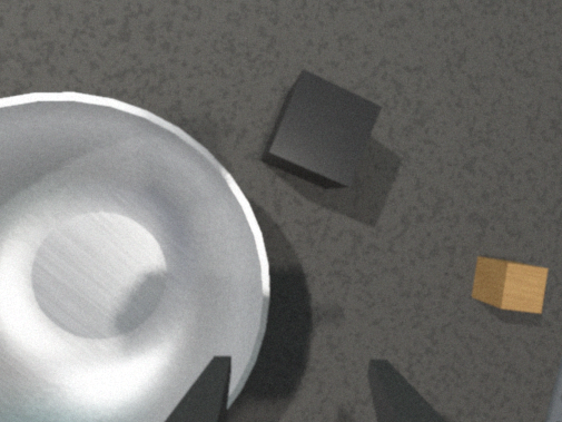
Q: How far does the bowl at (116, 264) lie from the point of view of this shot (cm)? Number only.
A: 21.7
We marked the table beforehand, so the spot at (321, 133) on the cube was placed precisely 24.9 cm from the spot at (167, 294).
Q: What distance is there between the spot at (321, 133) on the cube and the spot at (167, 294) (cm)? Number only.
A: 24.9
